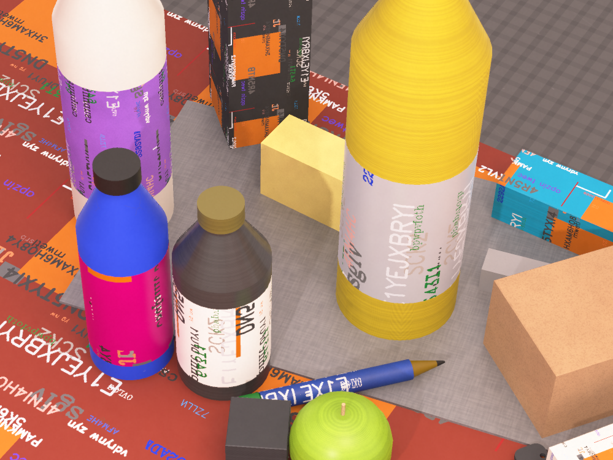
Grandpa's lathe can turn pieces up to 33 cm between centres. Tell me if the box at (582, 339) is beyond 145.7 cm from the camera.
no
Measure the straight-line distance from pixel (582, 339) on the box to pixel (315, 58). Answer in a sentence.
Taking depth into account, pixel (582, 339) on the box and pixel (315, 58) are 164.2 cm apart.
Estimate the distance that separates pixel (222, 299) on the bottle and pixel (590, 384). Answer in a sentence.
A straight line from pixel (222, 299) on the bottle to pixel (590, 384) would be 24.9 cm long.
